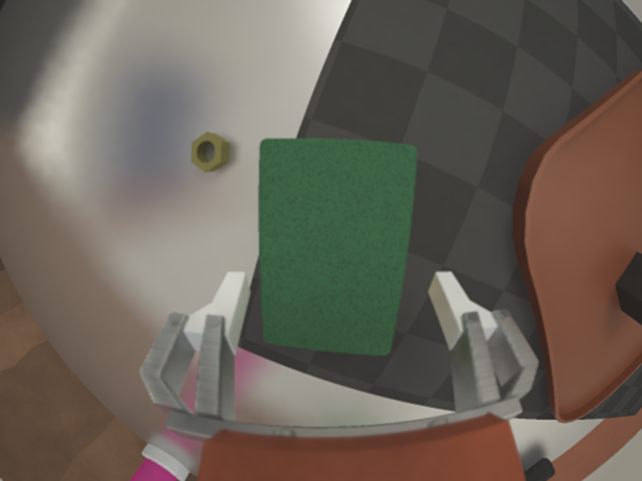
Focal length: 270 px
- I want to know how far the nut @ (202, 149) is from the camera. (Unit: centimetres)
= 13.6
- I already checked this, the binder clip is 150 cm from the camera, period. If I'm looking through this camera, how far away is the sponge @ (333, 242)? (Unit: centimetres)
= 10.6
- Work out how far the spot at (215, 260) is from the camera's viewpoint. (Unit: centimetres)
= 15.8
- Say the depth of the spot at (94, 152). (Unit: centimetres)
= 15.1
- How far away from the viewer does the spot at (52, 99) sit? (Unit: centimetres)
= 14.4
